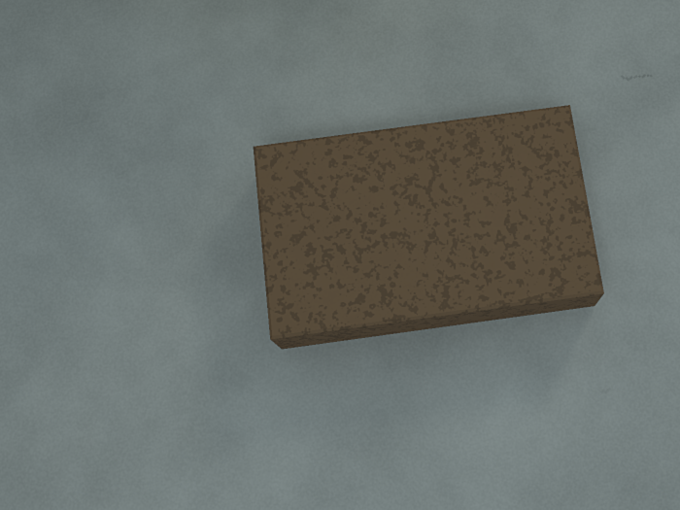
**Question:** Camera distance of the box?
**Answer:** about 0.323 m

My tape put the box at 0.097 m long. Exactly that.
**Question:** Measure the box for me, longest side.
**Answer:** 0.097 m

